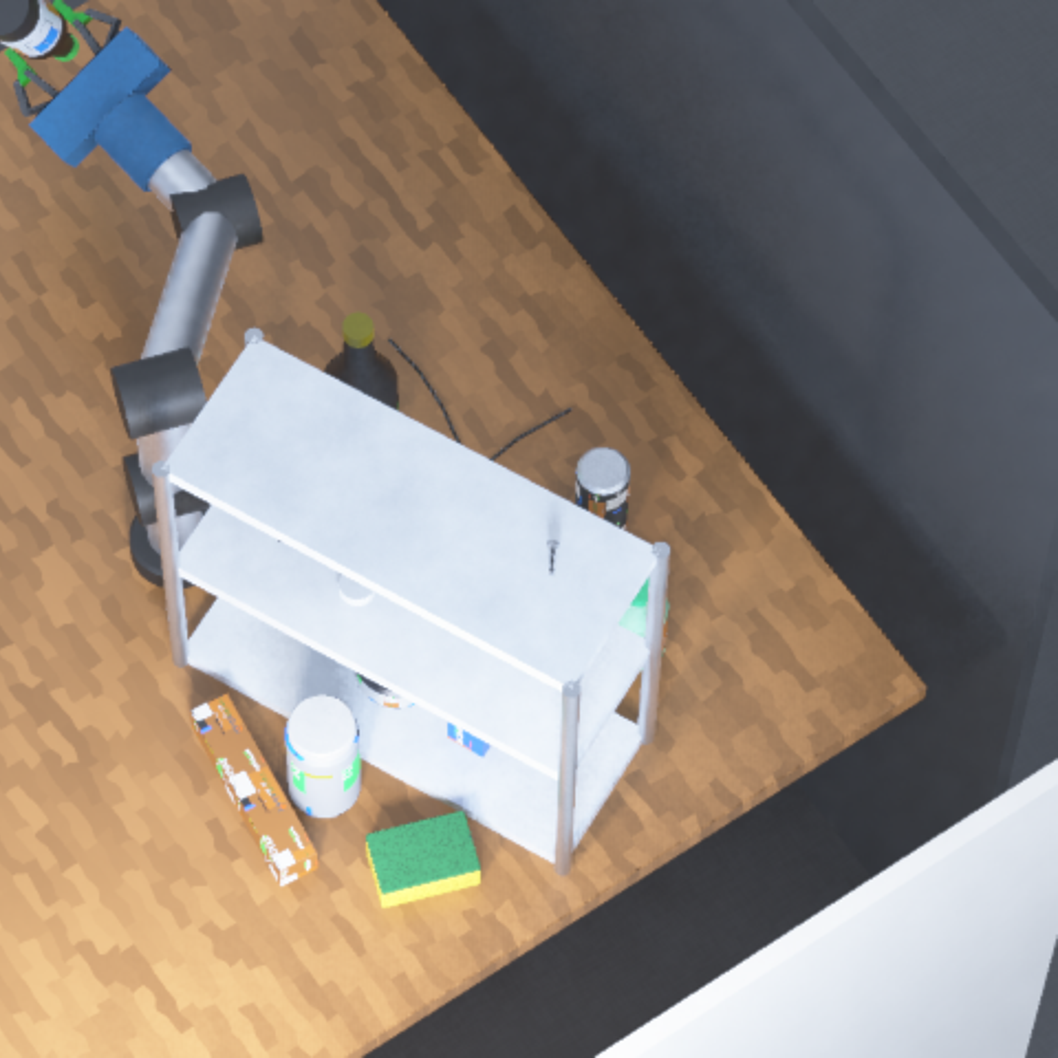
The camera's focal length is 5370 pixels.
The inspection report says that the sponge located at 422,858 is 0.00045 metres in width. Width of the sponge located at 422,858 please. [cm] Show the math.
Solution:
0.00045 metres can't be right, so I'll go by the picture.
Distance ≈ 523.0 cm
Opposite edges: (373, 871), (471, 846)
Apparent size = √((471 - 373)² + (871 - 846)²) = 101 px
Physical size = distance × apparent size / focal length = 523.0 × 101 / 5370 = 9.8 cm
